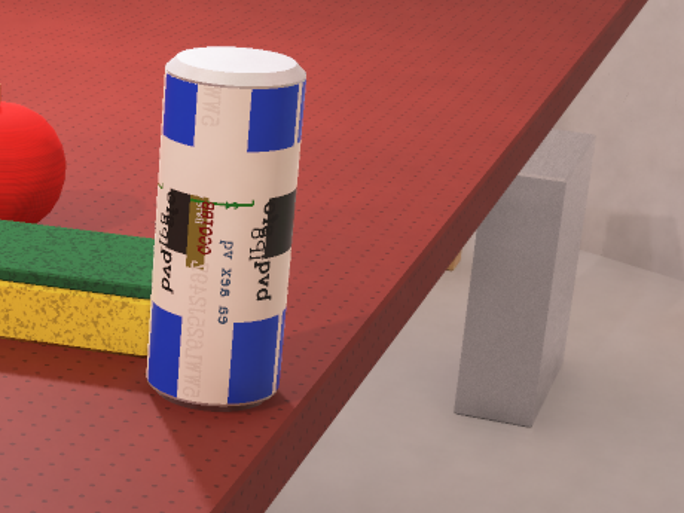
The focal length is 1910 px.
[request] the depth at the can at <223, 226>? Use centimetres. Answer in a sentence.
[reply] The can at <223, 226> has a depth from the camera of 71.5 centimeters.
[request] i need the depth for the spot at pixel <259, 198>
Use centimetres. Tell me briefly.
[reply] The spot at pixel <259, 198> sits 71.6 centimeters from the camera.
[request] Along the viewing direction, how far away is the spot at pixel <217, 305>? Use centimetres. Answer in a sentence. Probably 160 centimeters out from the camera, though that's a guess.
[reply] The scene depth at the spot at pixel <217, 305> is 72.5 centimeters.
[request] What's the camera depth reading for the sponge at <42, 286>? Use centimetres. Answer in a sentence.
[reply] Along the camera's viewing axis, the sponge at <42, 286> is 78.7 centimeters out.
